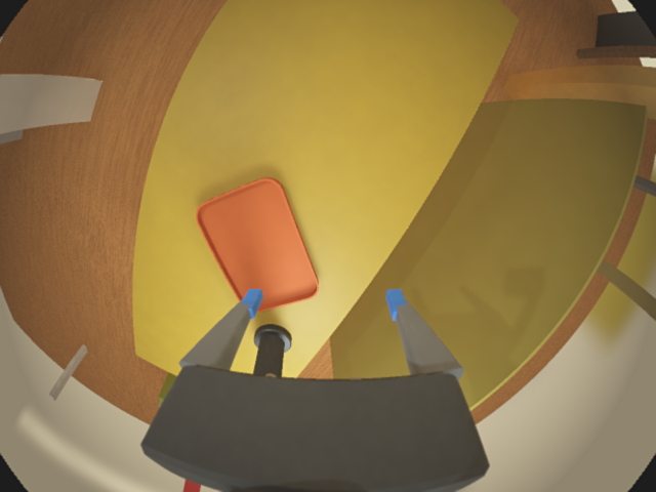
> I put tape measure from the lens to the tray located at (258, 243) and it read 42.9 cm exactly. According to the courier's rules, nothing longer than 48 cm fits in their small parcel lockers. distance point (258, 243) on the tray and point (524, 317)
55.9 cm.
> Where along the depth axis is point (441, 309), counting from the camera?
61.9 cm.
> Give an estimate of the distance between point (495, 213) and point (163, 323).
94.4 cm.
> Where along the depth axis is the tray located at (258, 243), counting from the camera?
42.9 cm.
